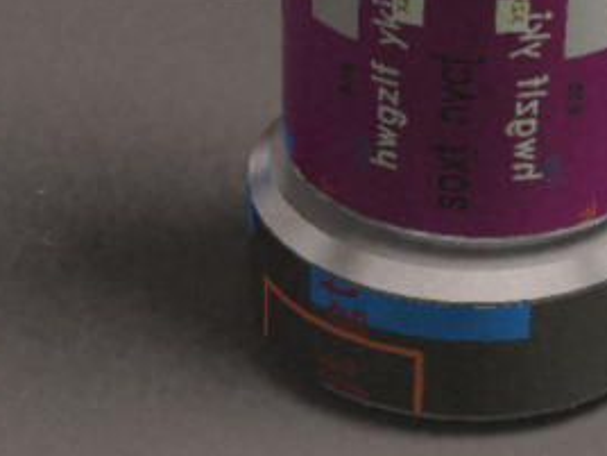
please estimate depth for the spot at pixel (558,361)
around 50.6 cm
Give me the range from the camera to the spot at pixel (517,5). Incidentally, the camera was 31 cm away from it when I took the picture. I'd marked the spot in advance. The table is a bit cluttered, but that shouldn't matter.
31 cm
